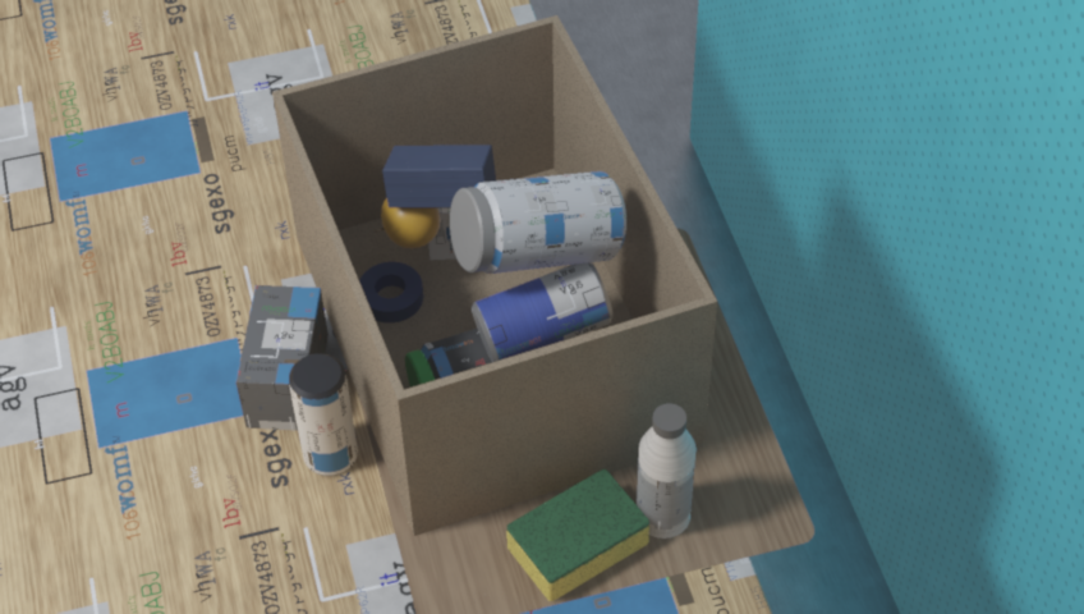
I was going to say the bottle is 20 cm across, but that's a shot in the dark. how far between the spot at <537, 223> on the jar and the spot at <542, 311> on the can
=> 10 cm
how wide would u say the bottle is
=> 5 cm
